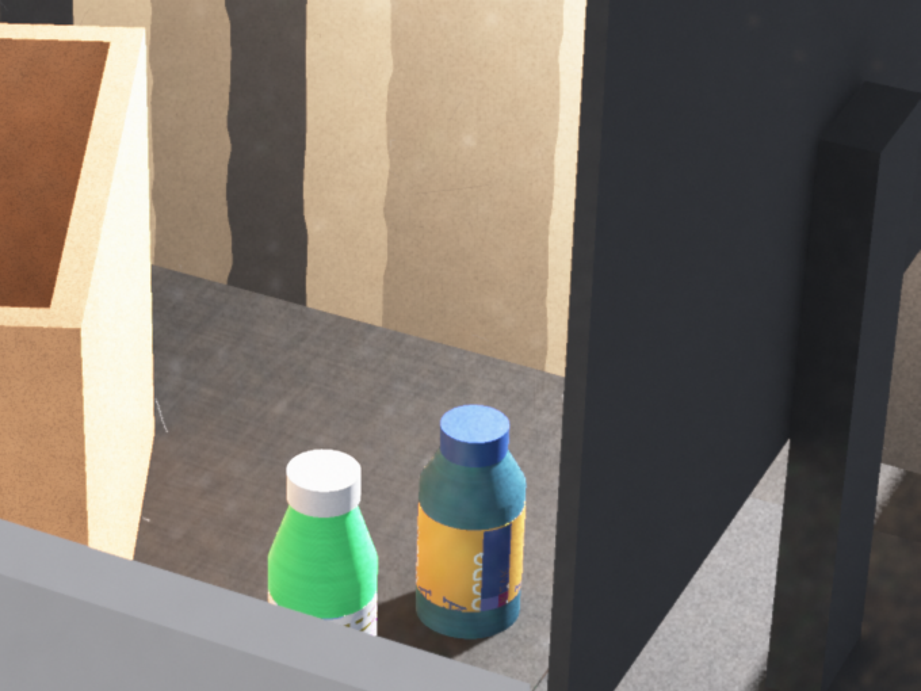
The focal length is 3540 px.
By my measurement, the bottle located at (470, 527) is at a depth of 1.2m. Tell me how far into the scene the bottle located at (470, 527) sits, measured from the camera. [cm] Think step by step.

Depth = 120.0 cm (from the question)
There's nothing to calculate: the depth is 120.0 cm.
